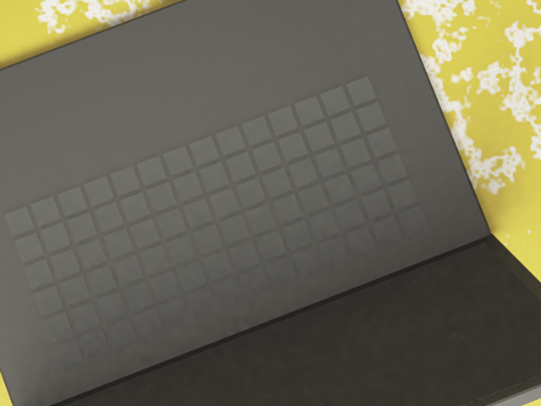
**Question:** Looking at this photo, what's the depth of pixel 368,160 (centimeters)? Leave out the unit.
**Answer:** 88.9

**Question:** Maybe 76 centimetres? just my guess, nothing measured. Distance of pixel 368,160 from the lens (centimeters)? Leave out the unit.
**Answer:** 88.9

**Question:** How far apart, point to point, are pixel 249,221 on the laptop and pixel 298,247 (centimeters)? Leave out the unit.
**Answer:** 3.7

